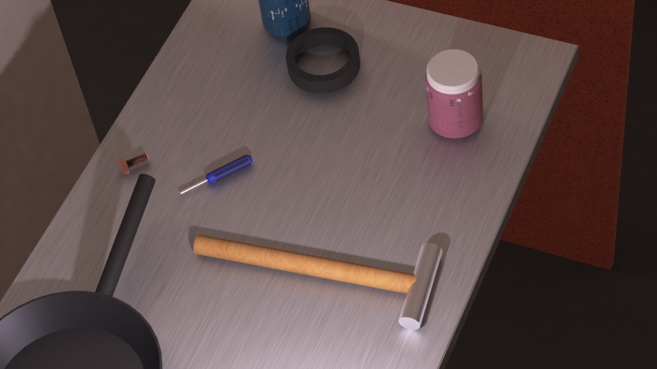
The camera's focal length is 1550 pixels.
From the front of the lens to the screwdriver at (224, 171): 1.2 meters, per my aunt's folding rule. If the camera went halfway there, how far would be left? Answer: Going by the figure you gave, it's 0.6 meters.
